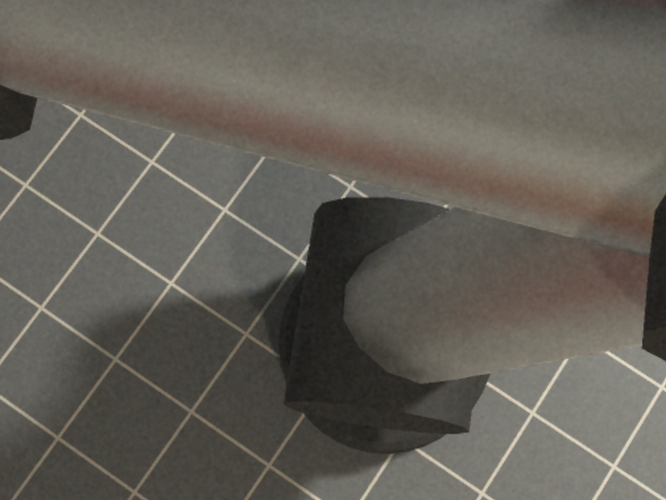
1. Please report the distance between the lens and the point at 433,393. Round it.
51 centimetres
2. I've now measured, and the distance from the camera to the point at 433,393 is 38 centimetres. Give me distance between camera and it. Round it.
38 centimetres
